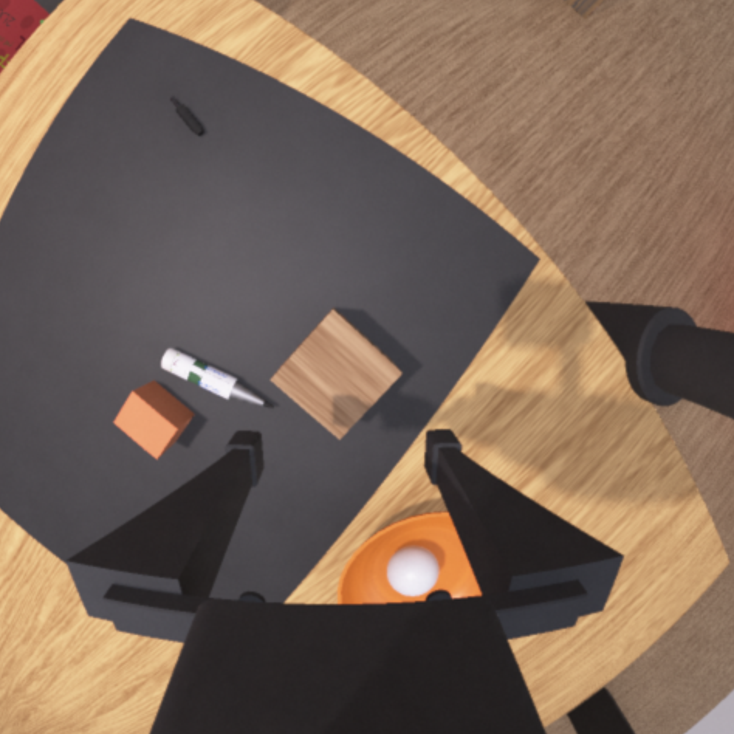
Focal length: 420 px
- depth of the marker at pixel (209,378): 286 mm
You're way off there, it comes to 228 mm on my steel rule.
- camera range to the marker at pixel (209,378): 228 mm
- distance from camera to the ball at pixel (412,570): 236 mm
